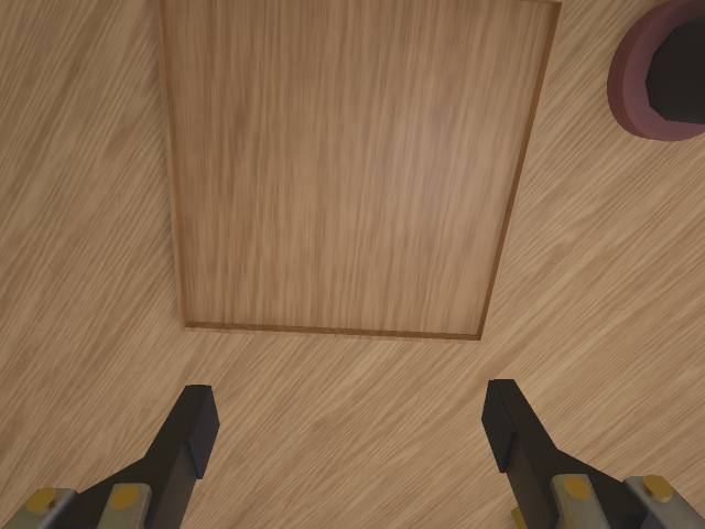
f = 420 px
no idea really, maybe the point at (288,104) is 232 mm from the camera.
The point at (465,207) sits 317 mm from the camera.
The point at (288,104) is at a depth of 281 mm.
